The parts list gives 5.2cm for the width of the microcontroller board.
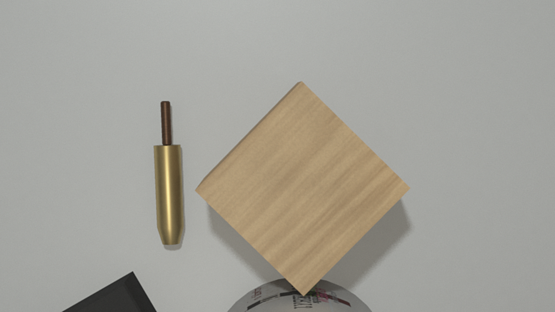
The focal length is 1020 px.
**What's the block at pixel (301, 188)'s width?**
5.6cm

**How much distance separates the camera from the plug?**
41.1cm

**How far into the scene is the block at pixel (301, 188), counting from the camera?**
36.8cm

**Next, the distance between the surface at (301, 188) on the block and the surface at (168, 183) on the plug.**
6.8cm

